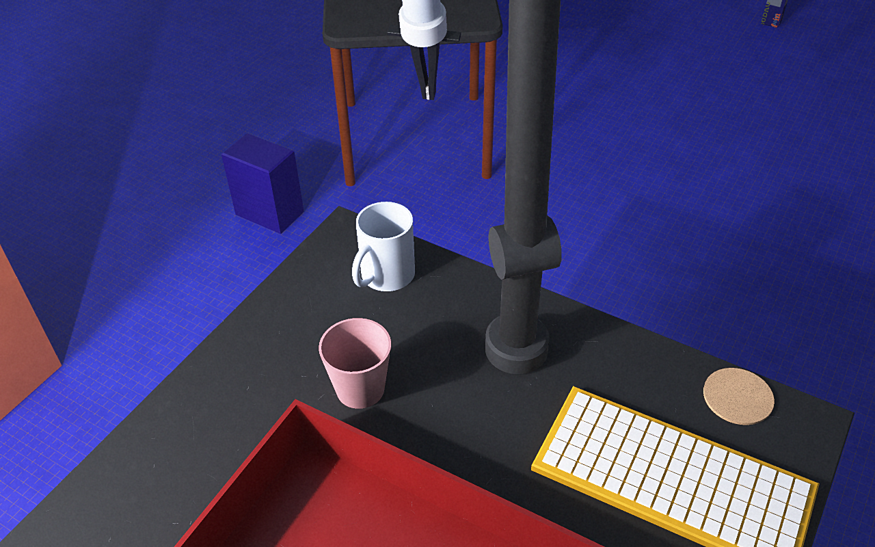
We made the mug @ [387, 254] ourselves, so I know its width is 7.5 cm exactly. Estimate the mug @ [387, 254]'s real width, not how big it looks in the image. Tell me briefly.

Using the given value, 7.5 cm.

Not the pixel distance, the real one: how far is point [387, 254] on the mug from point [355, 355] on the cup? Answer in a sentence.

I get 14.7 cm.

